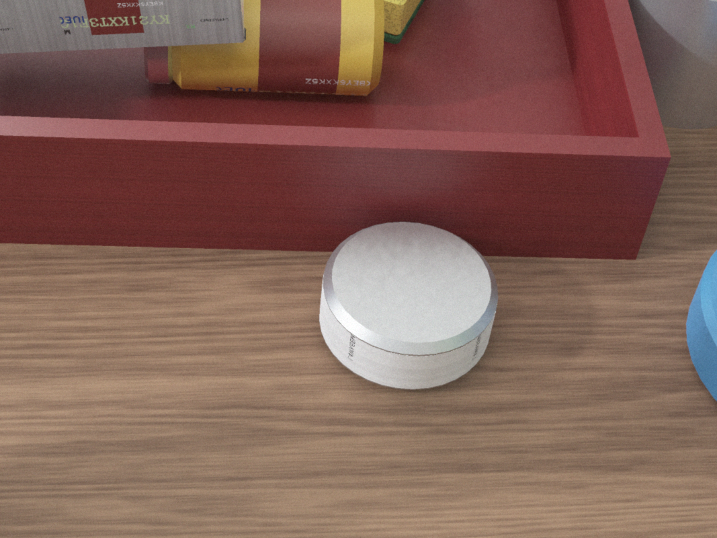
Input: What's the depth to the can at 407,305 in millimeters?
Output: ~659 millimeters
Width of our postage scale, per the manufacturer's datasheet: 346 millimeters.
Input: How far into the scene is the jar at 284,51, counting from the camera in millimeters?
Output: ~756 millimeters
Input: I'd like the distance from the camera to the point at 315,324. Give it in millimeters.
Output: ~692 millimeters
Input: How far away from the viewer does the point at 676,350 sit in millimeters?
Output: ~700 millimeters
